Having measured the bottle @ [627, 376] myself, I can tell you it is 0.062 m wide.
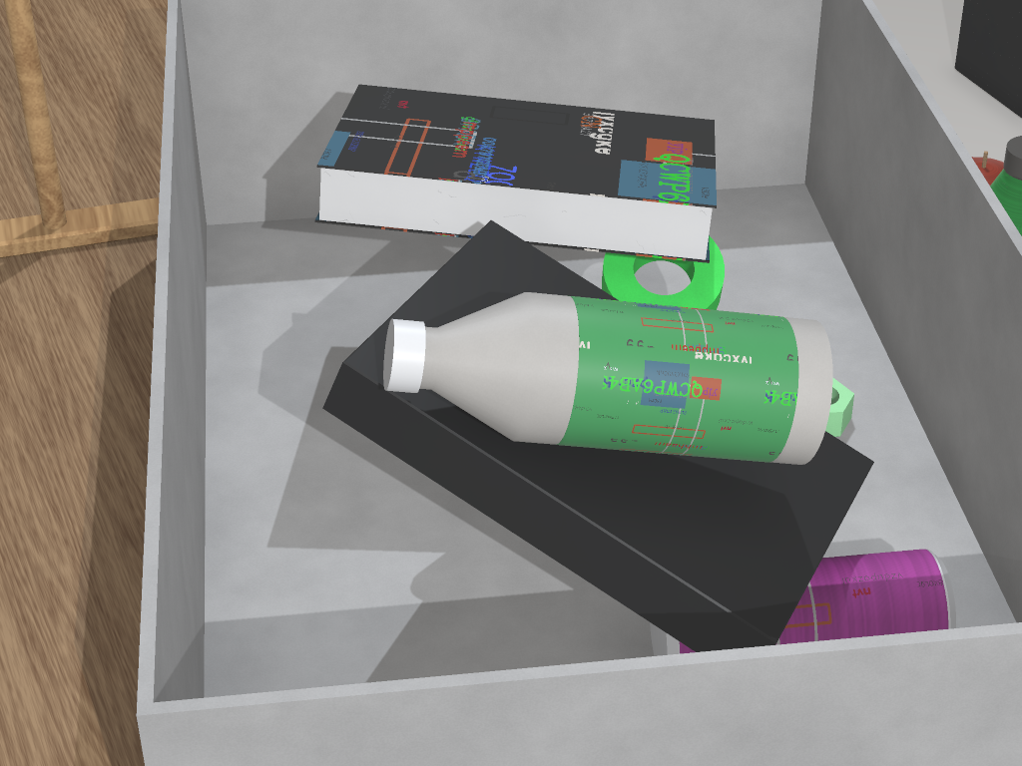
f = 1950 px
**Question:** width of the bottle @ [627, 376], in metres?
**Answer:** 0.062 m

